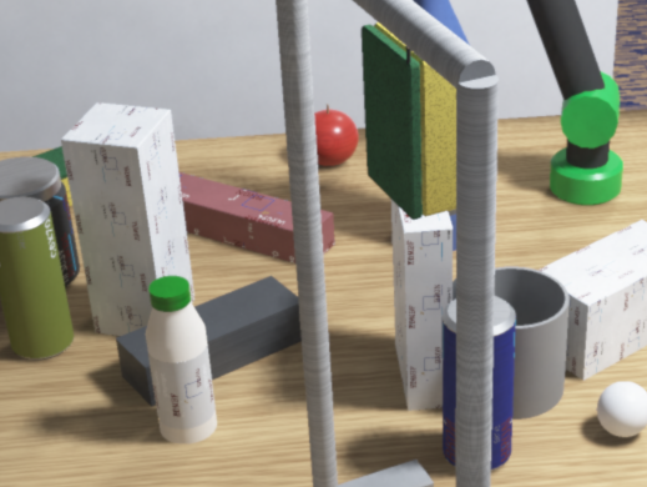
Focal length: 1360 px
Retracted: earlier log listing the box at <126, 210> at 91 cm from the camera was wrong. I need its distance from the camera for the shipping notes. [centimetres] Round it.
113 cm

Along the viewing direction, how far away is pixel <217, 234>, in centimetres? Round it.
133 cm

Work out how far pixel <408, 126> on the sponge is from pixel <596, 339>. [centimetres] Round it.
49 cm

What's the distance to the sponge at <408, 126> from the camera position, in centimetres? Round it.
67 cm

